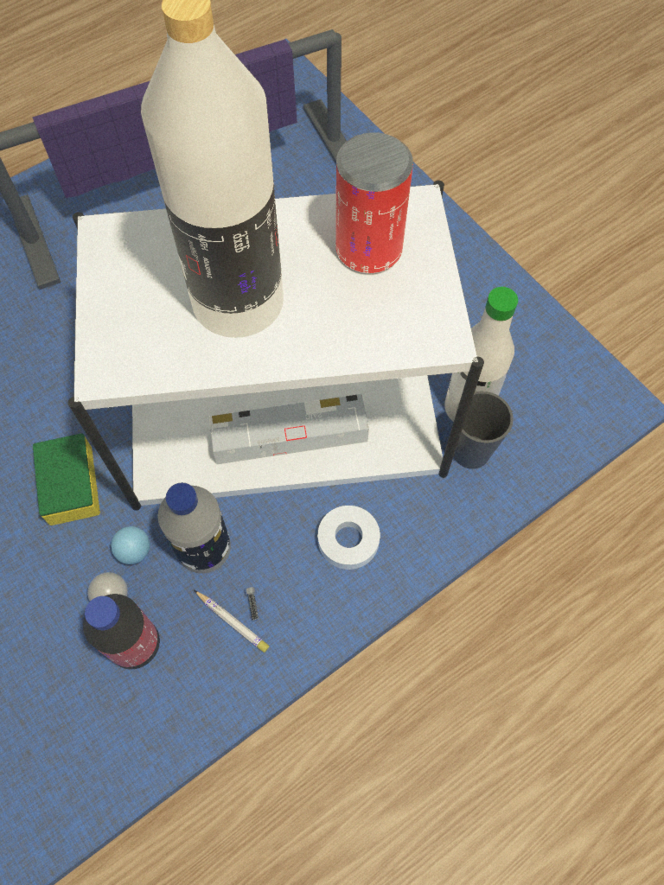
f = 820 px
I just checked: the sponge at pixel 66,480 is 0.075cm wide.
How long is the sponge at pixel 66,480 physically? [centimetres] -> 9.8cm
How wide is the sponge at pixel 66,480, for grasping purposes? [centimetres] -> About 6.4cm, going by the photo. Is 0.075cm a typo?
